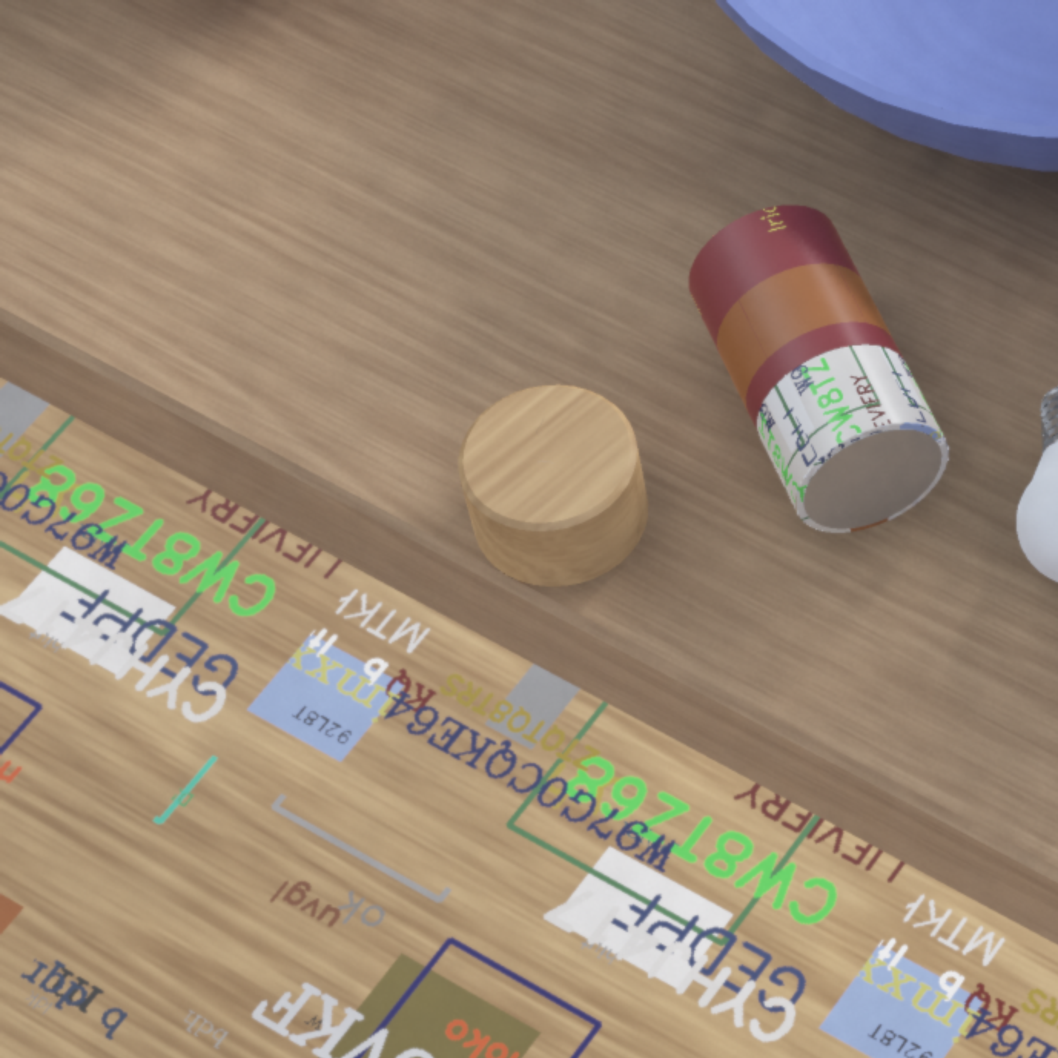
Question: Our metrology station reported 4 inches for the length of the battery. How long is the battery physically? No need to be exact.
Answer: 4 inches

